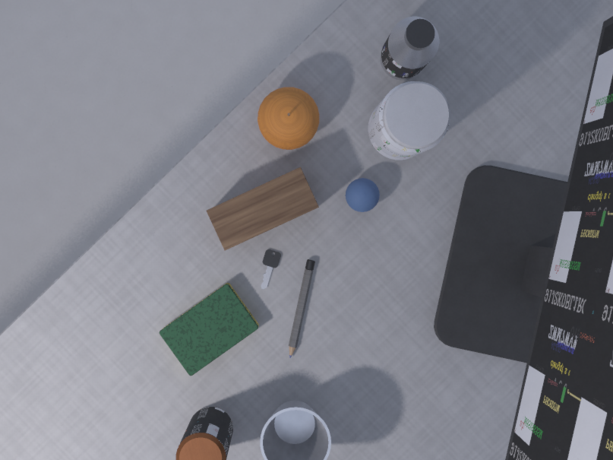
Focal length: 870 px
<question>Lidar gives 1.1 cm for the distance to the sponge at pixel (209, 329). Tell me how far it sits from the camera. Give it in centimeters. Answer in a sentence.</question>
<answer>It looks closer to 101.1 cm, so I'd double-check that 1.1 cm.</answer>
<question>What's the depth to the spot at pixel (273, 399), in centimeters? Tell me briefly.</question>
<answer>Somewhere near 103.9 cm.</answer>
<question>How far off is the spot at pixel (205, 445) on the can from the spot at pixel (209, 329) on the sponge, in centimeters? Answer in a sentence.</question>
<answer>That's roughly 15.4 cm.</answer>
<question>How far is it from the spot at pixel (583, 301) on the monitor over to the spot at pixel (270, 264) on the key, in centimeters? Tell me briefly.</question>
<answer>Straight line: 38.1 cm.</answer>
